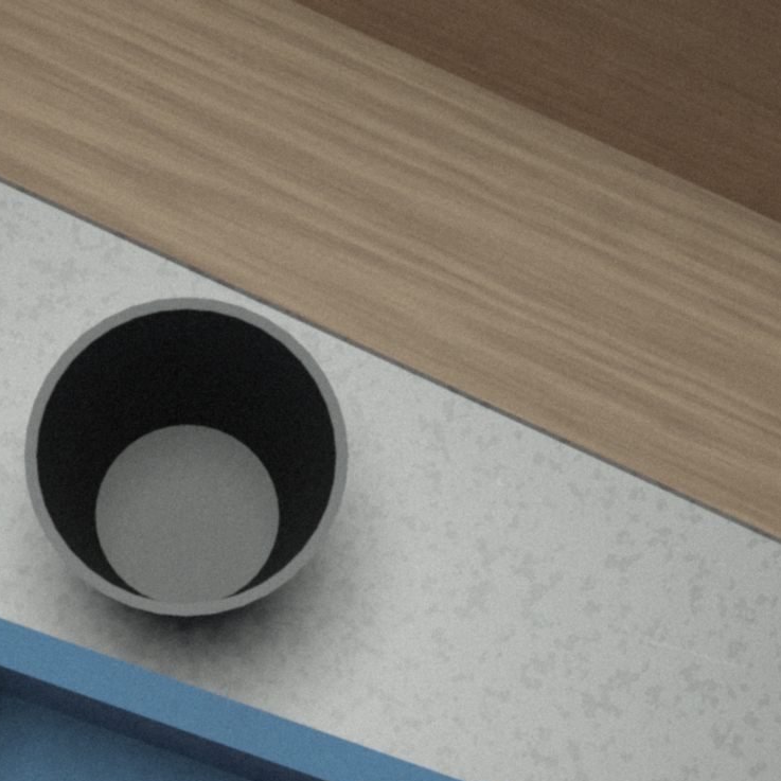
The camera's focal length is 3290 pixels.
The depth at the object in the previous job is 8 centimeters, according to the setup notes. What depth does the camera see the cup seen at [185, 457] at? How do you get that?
Physical size: about 8.0 cm
Edge pixels: (73, 343), (299, 569)
Size in pixels = sqrt((299 - 73)^2 + (569 - 343)^2) = 320 px
Depth = focal length * physical size / size in pixels = 3290 * 8.0 / 320 = 82.2 cm
